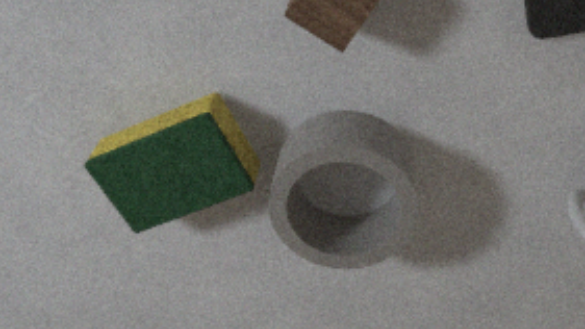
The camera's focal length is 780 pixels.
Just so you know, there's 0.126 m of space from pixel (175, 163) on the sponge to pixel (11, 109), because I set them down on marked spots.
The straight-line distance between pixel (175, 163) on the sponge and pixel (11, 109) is 0.126 m.
